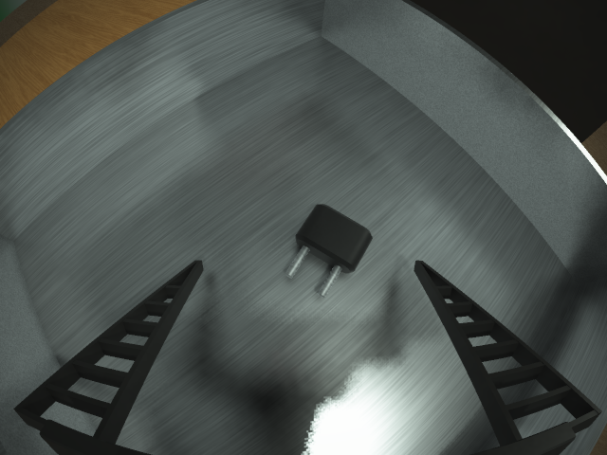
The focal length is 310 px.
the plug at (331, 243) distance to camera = 15.2 centimeters.
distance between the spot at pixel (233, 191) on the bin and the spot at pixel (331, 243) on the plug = 6.6 centimeters.
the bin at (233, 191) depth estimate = 17.6 centimeters.
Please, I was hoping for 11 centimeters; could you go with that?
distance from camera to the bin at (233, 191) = 17.6 centimeters.
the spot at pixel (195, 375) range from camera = 13.9 centimeters.
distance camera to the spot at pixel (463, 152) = 19.9 centimeters.
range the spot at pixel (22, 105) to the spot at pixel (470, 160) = 41.4 centimeters.
